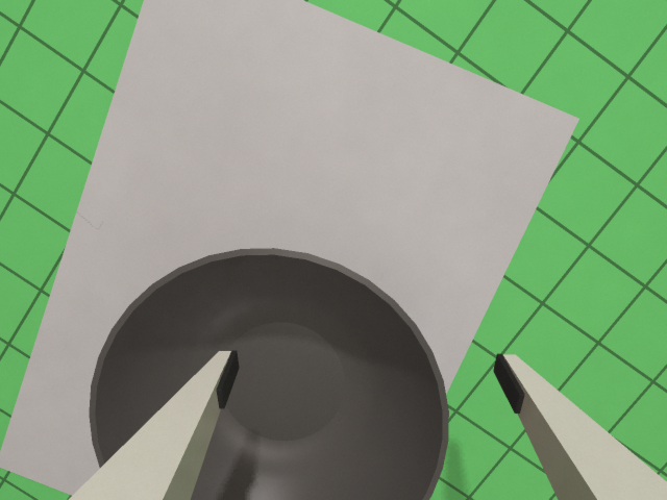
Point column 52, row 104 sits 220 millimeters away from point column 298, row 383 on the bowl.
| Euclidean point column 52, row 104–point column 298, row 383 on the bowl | 220 millimeters |
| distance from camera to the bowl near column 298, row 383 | 236 millimeters |
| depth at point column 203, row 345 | 230 millimeters |
